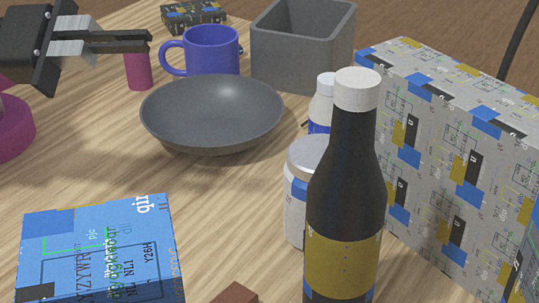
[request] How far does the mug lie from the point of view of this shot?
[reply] Close to 77.7 cm.
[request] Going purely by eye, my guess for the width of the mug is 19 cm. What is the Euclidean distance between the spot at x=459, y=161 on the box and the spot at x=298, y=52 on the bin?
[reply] Approximately 36.2 cm.
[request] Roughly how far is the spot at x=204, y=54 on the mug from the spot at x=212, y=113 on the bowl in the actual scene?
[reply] It's about 7.7 cm.
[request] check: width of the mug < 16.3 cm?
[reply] yep
